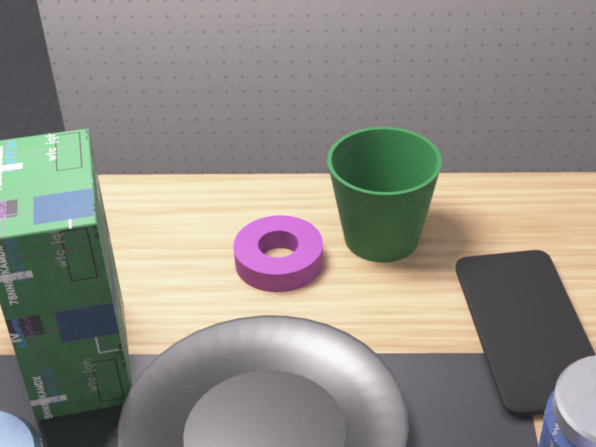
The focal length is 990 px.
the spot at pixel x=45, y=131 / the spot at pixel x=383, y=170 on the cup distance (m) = 1.83
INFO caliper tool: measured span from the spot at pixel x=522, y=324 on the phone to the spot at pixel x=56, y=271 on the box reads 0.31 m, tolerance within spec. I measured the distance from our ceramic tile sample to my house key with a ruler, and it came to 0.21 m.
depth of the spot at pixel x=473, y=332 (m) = 0.675
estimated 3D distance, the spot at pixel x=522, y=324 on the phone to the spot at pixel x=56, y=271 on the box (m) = 0.31
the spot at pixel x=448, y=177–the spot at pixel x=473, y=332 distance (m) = 0.175
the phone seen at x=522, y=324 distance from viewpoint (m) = 0.667
